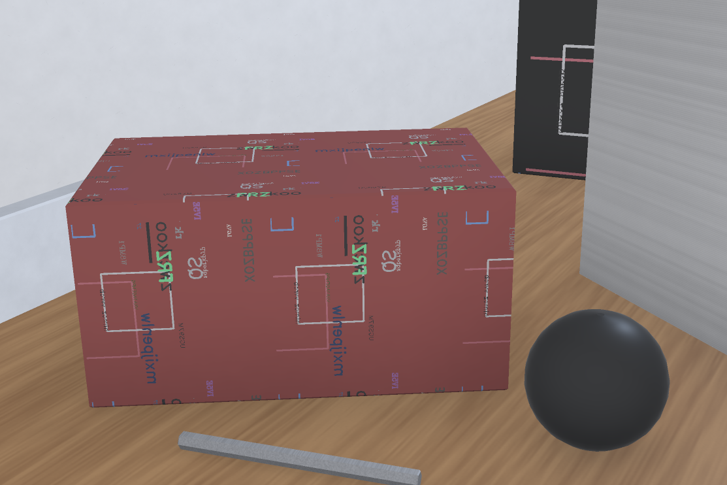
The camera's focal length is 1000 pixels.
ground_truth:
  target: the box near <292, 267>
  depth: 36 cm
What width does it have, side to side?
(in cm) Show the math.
Distance = 36.0 cm (as stated)
Edge pixels: (74, 274), (512, 255)
Span in the image = √((512 - 74)² + (274 - 255)²) = 438 px
Actual span = distance × span in the image / focal length = 36.0 × 438 / 1000 = 15.8 cm
